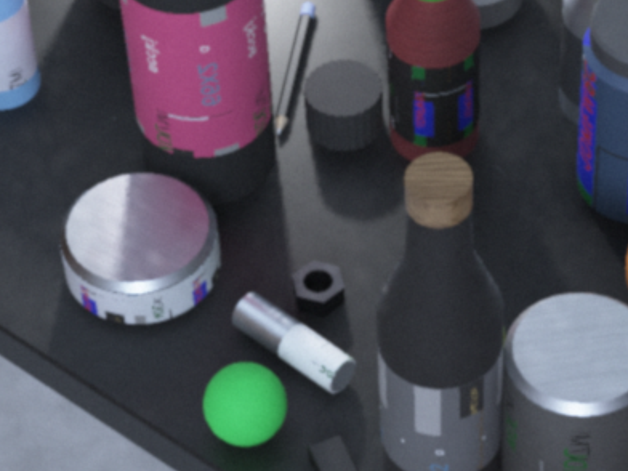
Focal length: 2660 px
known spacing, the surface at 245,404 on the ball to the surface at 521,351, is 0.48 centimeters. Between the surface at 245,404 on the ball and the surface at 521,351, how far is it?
It looks closer to 16 centimeters, so I'd double-check that 0.48 centimeters.
